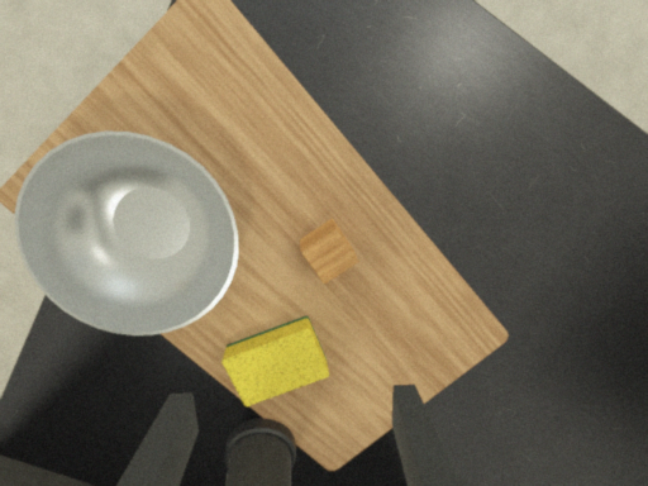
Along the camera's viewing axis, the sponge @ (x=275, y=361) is 44.4 centimetres out.
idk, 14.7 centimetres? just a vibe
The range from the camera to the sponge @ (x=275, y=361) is 44.4 centimetres.
